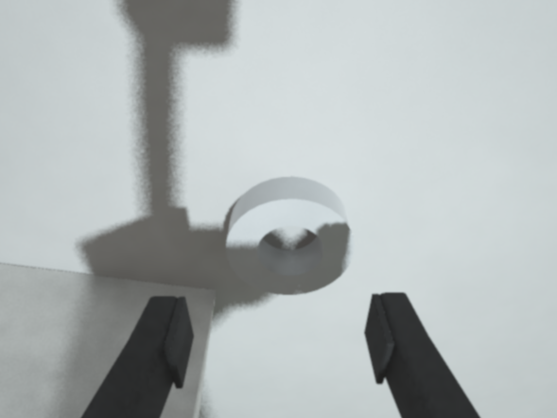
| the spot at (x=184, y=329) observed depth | 12 cm |
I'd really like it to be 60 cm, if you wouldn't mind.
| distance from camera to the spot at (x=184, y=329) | 12 cm |
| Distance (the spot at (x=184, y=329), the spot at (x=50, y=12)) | 12 cm |
